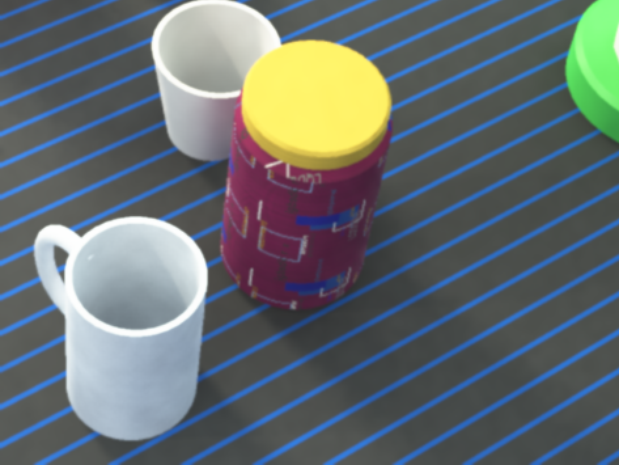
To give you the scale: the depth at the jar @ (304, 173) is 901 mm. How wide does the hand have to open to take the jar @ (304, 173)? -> About 80 mm.
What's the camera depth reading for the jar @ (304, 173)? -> 901 mm.
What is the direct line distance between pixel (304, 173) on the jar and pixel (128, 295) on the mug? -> About 128 mm.
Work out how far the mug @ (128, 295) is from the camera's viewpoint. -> About 950 mm.
